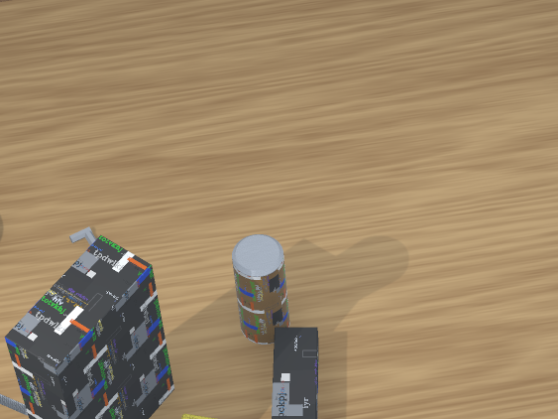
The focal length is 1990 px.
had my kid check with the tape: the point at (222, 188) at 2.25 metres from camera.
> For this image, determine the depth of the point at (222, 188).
2.25 metres
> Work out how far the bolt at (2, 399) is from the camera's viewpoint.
approx. 2.08 metres
